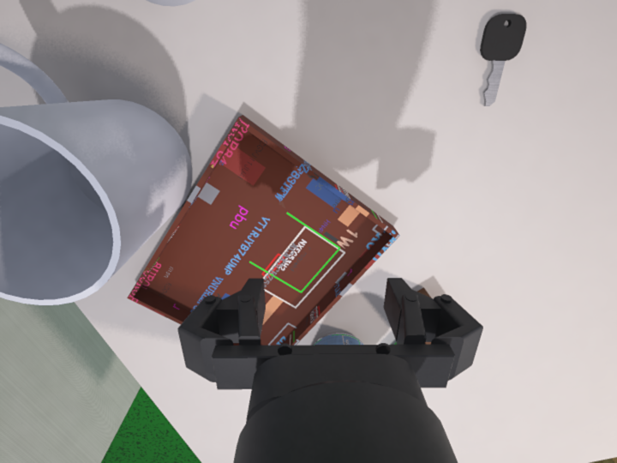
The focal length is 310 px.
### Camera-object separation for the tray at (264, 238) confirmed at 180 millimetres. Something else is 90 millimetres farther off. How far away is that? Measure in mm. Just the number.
270

